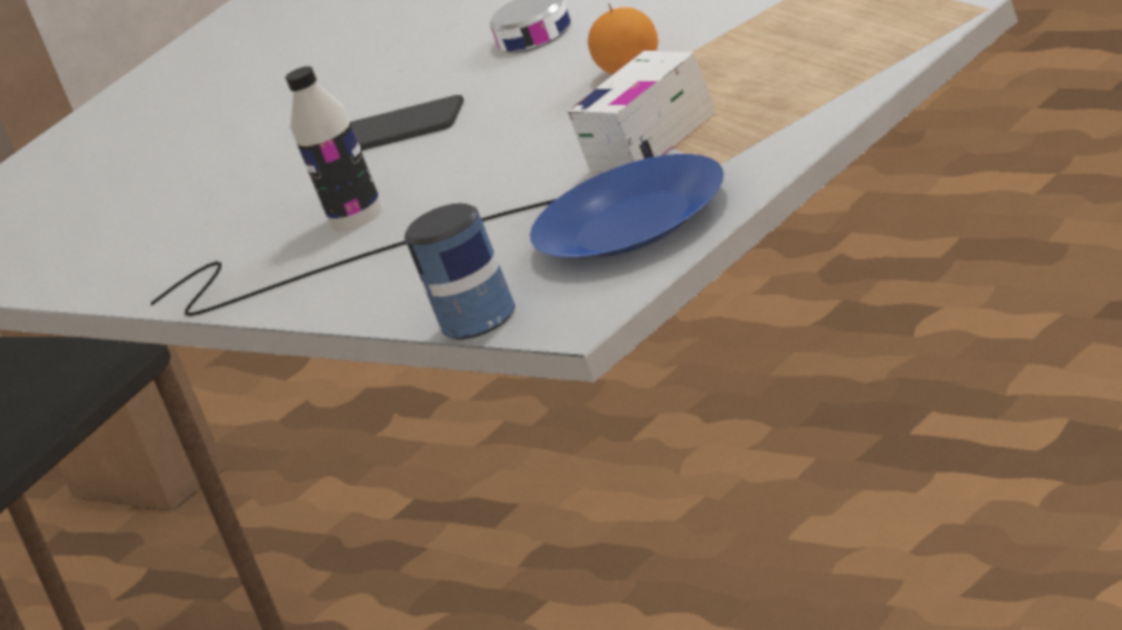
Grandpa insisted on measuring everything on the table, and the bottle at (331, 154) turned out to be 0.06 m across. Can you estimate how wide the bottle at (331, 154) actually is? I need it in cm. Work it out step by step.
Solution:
Real size = 6.0 cm (from the question)
Answer: 6.0 cm
